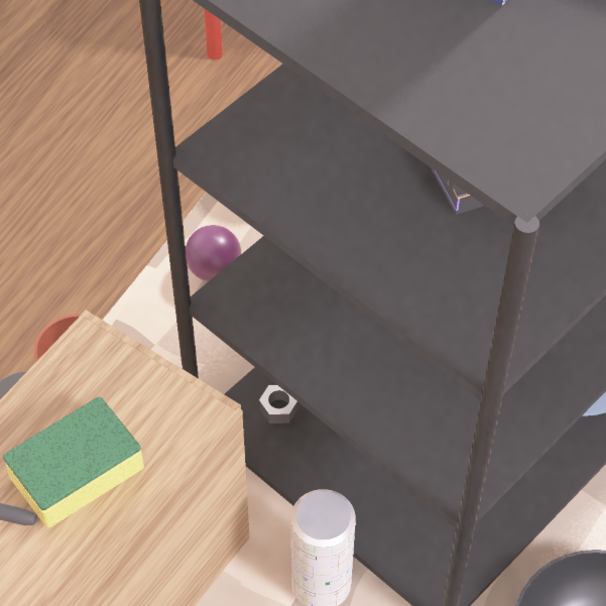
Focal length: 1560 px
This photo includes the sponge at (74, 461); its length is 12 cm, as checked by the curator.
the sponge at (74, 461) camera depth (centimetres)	154
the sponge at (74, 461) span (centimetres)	12
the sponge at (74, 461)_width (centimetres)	9
